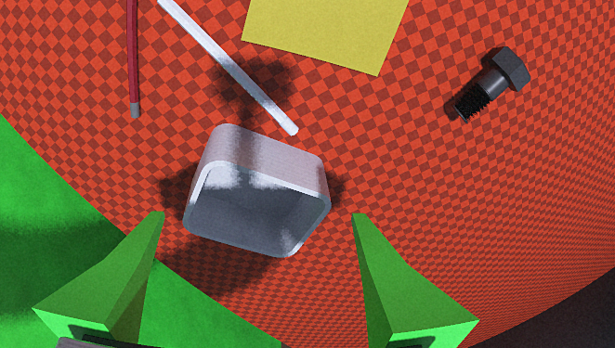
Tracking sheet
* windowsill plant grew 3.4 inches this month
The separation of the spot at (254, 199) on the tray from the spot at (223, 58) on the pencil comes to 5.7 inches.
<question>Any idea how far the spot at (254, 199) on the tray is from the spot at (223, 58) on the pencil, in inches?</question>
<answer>5.7</answer>
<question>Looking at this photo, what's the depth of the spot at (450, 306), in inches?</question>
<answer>4.3</answer>
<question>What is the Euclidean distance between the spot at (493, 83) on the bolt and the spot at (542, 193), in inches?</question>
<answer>9.1</answer>
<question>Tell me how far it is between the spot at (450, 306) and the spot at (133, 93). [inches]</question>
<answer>9.9</answer>
